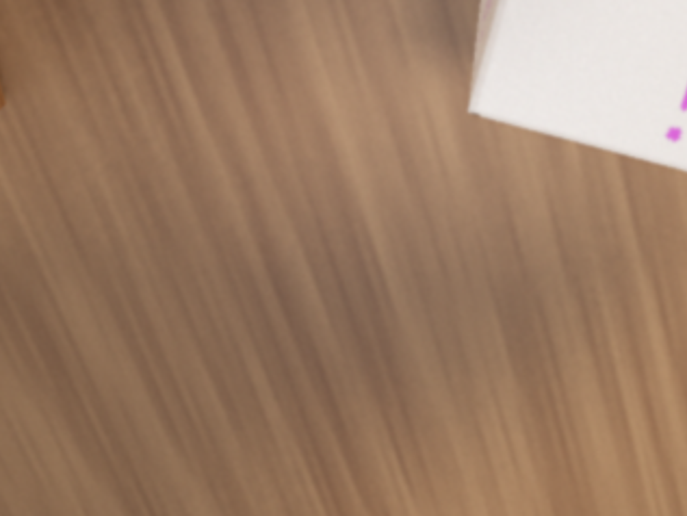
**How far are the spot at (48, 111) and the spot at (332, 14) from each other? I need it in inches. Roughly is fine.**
About 2 inches.

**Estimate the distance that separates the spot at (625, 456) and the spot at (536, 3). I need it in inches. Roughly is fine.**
About 5 inches.

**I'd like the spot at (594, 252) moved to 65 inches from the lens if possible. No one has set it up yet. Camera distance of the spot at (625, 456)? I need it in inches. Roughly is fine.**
About 9 inches.

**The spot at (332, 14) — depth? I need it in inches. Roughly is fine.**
About 8 inches.

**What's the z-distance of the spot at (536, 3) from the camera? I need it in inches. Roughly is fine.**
About 5 inches.

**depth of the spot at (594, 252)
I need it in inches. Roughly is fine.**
About 8 inches.

